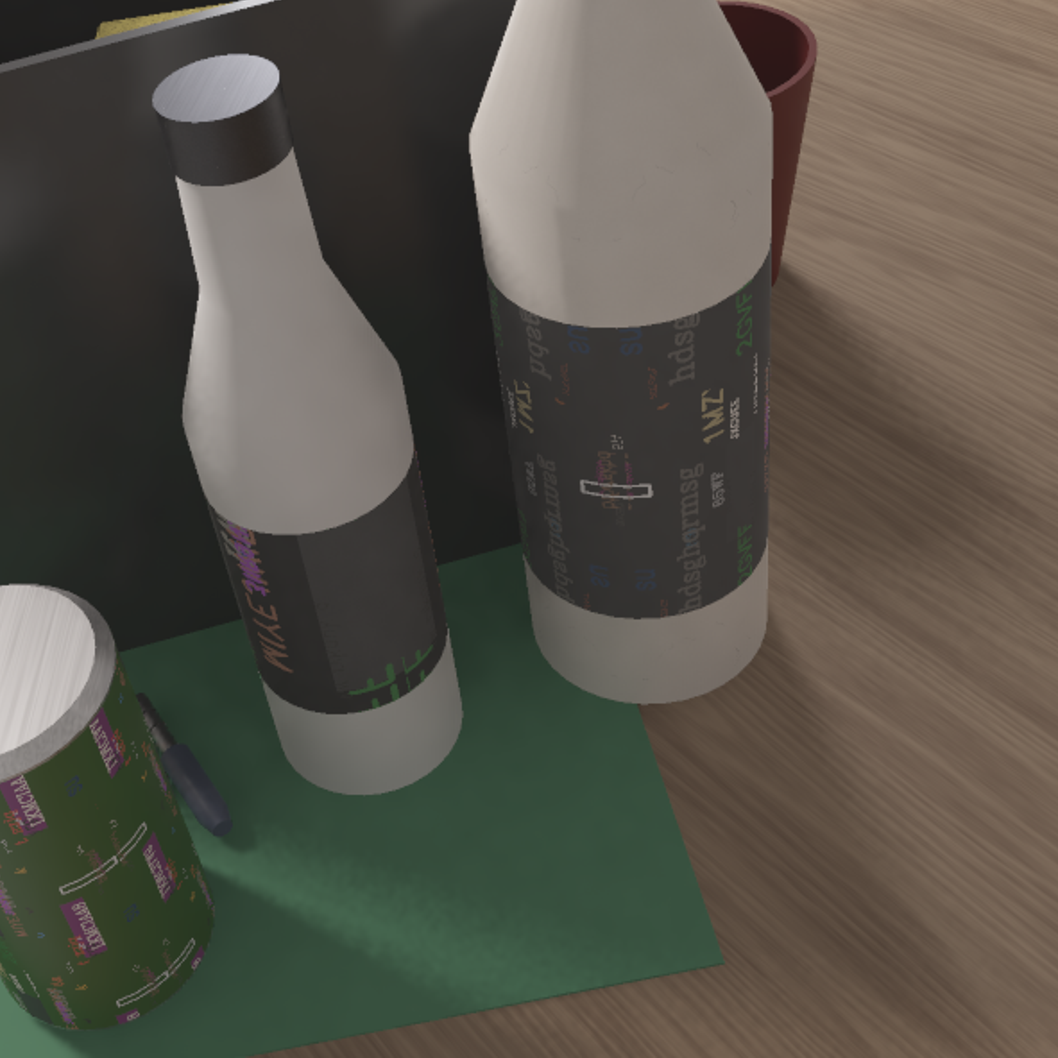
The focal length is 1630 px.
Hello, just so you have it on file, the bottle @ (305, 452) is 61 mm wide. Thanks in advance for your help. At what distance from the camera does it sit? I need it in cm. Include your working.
True size ~ 6.1 cm (given)
Endpoints: (191, 445), (405, 404)
Size in the image = sqrt((405 - 191)**2 + (445 - 404)**2) = 218 px
Distance = focal length * true size / size in the image = 1630 * 6.1 / 218 = 45.6 cm
